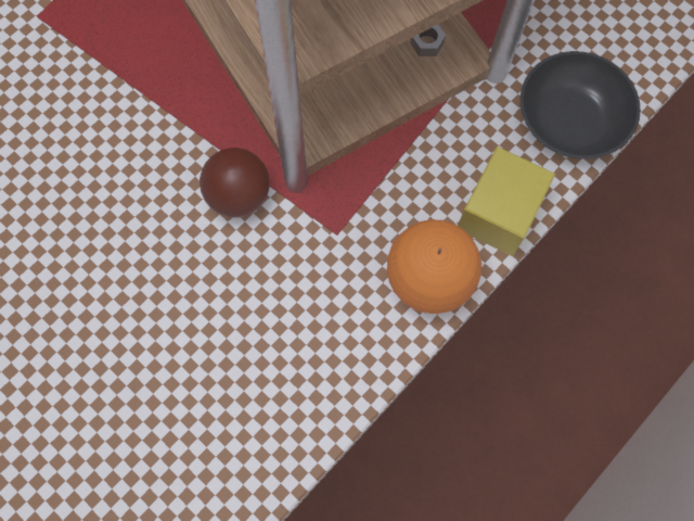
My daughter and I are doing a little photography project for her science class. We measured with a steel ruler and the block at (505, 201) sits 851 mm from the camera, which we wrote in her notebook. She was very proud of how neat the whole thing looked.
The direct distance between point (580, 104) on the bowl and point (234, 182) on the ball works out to 415 mm.
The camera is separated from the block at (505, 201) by 851 mm.
